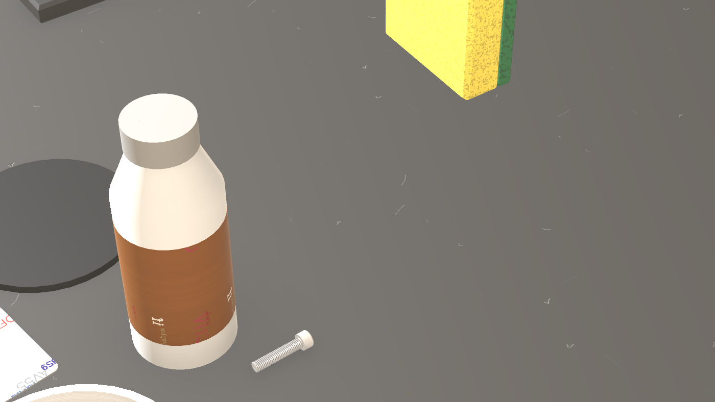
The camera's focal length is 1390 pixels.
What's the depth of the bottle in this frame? 54 cm
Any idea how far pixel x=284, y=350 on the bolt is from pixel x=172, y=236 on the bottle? 8.2 cm
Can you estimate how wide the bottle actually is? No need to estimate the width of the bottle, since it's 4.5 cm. 4.5 cm
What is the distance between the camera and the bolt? 59.1 cm
